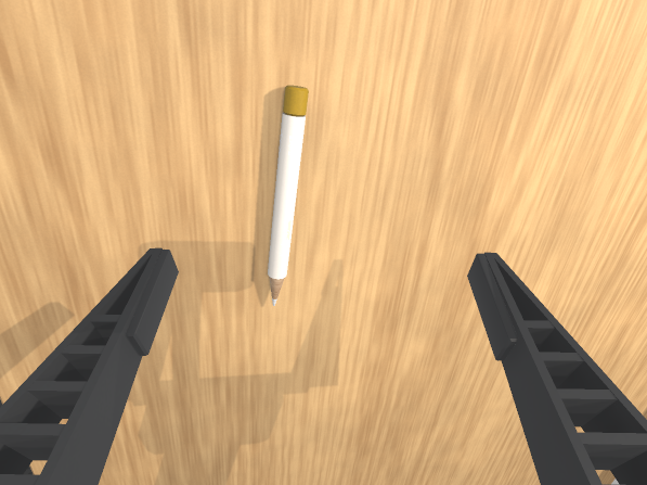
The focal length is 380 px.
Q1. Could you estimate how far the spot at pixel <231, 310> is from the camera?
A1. Around 237 mm

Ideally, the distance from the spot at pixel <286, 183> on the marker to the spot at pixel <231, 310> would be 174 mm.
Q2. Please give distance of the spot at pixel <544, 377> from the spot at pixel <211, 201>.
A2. Around 168 mm

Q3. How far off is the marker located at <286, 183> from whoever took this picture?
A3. Around 195 mm

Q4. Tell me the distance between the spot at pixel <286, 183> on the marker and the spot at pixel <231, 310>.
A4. Around 92 mm

